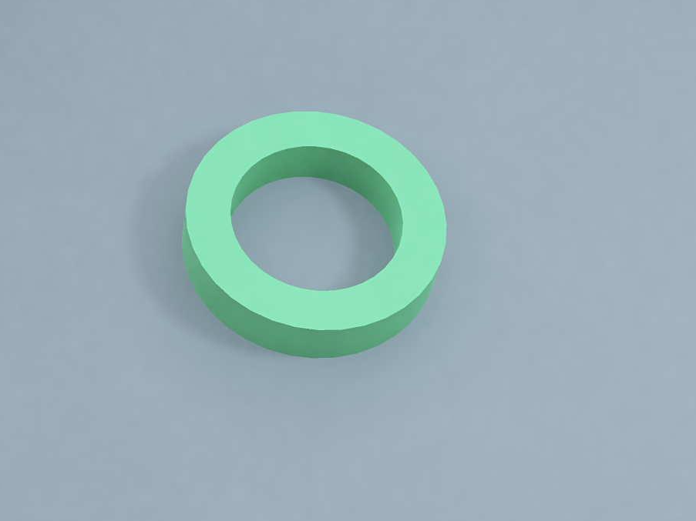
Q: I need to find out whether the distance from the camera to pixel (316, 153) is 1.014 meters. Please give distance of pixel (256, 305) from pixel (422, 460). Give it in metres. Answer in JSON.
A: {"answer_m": 0.096}
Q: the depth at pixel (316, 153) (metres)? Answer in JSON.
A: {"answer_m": 0.886}
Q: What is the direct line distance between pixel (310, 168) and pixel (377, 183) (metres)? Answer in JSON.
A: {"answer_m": 0.033}
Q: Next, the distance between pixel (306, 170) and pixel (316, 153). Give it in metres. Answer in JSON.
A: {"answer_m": 0.014}
